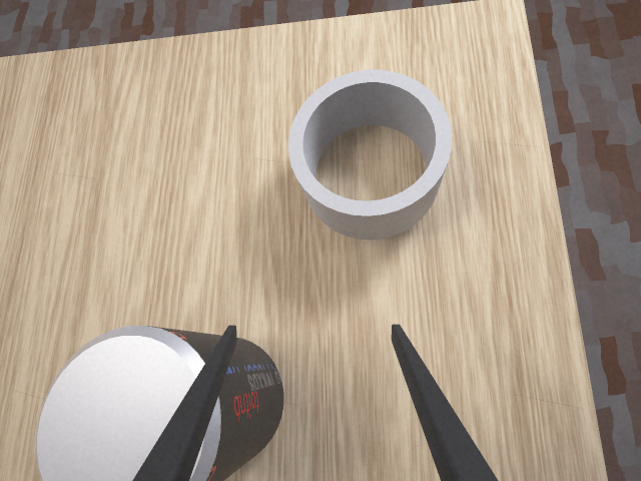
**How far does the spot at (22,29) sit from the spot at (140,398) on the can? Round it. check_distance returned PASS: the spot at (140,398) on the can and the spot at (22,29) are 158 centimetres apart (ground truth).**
158 centimetres

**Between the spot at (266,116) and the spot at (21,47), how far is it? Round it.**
140 centimetres

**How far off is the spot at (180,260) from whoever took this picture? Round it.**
24 centimetres

